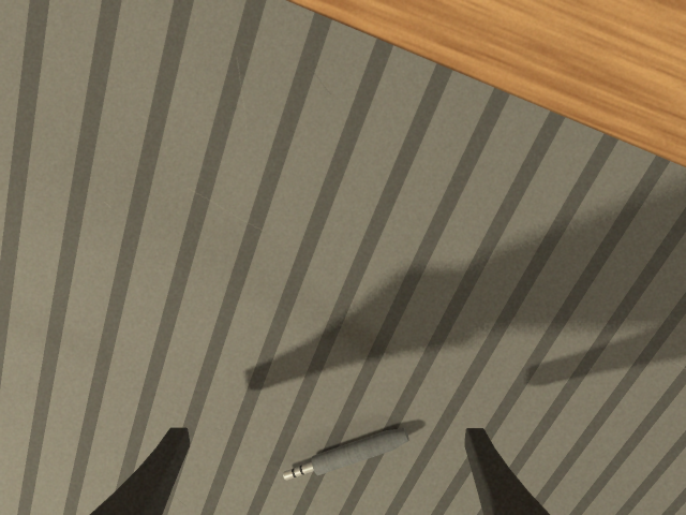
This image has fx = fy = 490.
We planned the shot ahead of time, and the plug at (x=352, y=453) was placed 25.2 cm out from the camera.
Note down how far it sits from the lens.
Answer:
25.2 cm
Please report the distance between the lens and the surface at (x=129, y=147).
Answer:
20 cm
